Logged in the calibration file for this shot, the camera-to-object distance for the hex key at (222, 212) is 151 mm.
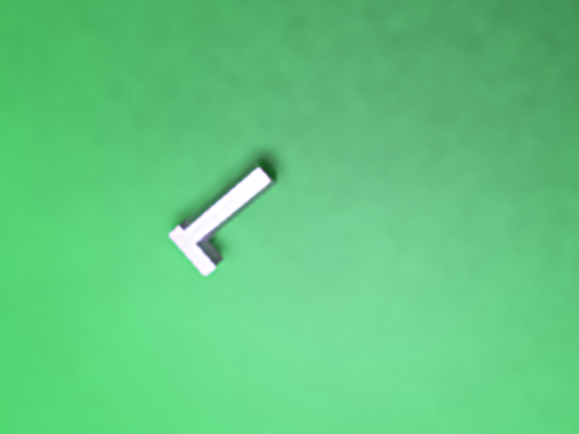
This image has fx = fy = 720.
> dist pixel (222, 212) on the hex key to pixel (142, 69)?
34 mm
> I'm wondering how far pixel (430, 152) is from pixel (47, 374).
114 mm
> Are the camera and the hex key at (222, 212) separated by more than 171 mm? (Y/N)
N
